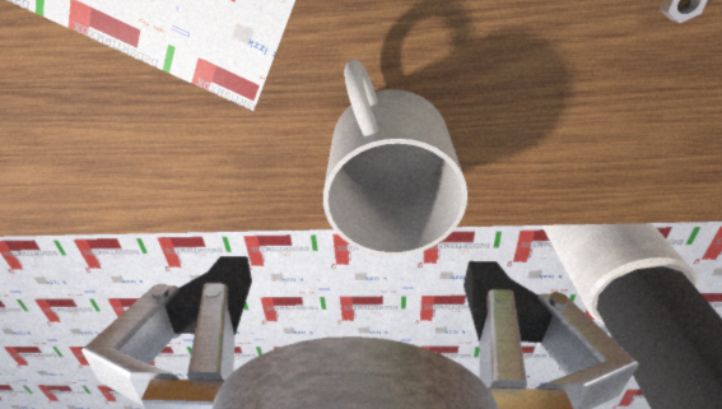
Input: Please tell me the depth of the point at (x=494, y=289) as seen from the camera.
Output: 11.7cm
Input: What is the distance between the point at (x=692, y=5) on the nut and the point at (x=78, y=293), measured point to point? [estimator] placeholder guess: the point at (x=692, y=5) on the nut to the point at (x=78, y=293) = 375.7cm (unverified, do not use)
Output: 181.2cm
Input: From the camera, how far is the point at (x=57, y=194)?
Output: 34.8cm
